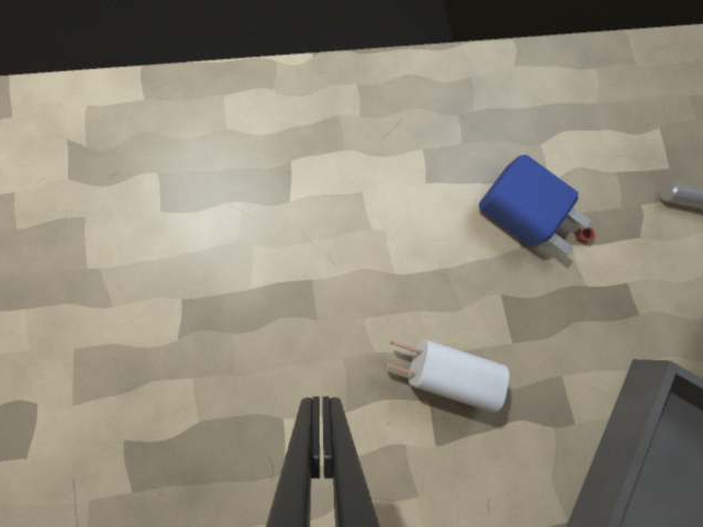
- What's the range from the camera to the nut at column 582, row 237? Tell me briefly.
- 27.6 centimeters or so.
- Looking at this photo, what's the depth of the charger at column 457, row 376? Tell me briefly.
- Close to 22.5 centimeters.
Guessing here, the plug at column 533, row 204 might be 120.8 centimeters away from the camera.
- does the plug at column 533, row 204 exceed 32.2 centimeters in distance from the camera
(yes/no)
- No.
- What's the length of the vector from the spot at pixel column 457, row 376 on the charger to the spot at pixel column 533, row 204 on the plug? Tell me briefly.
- My estimate is 11.2 centimeters.
